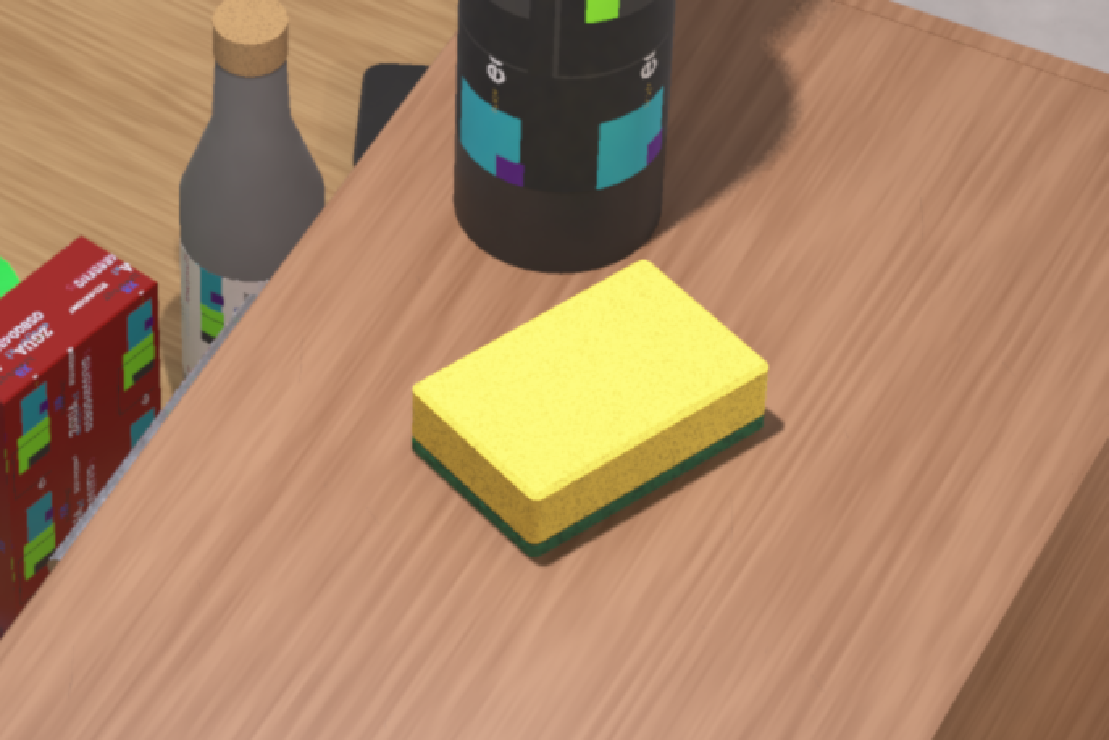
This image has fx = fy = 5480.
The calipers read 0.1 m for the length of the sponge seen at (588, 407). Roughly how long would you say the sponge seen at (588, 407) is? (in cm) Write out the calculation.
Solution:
Physical span ~ 10.0 cm (as stated)
There's nothing to calculate: the length is 10.0 cm.
